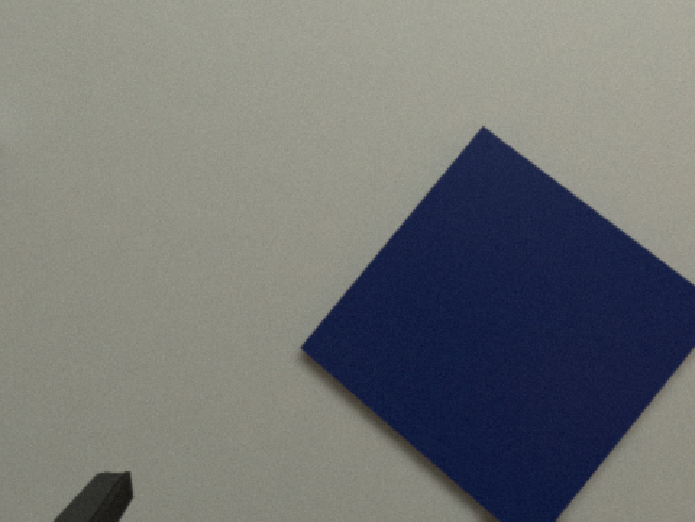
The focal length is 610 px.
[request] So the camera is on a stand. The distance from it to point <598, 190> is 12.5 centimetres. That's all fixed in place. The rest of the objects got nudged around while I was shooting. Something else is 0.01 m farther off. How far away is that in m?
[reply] 0.135
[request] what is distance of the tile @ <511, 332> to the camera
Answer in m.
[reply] 0.122
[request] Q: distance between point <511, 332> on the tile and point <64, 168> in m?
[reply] 0.106
